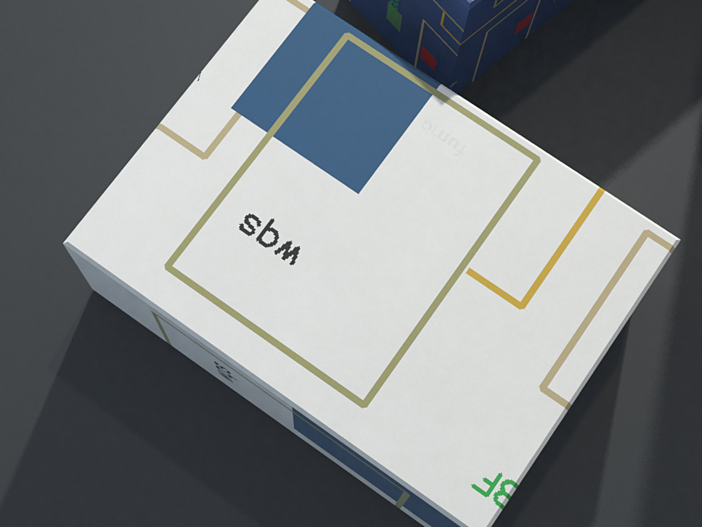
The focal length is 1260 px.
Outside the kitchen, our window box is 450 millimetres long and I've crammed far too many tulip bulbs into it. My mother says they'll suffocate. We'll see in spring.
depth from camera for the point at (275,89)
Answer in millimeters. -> 264
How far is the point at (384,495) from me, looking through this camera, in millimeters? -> 275
